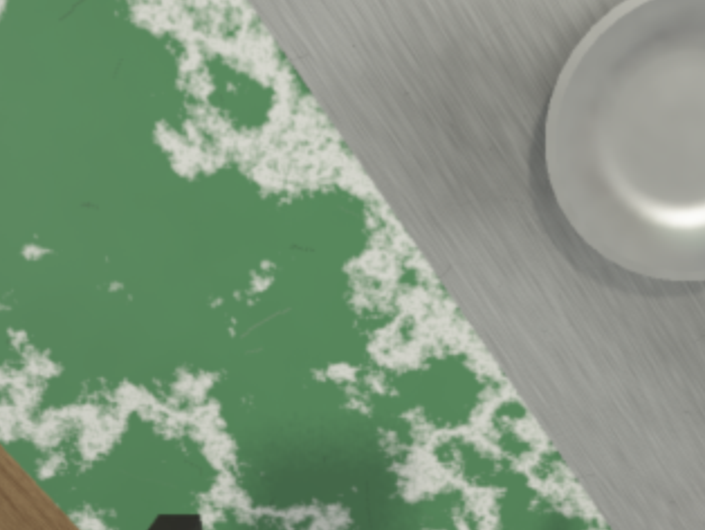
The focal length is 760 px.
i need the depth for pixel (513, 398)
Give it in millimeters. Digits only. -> 260
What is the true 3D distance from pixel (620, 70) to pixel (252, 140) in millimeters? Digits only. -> 114
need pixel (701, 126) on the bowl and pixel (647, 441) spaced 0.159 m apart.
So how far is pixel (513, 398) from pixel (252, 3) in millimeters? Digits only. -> 152
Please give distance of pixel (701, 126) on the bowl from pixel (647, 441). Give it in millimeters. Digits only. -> 111
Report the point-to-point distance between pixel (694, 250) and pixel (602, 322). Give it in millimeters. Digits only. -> 40
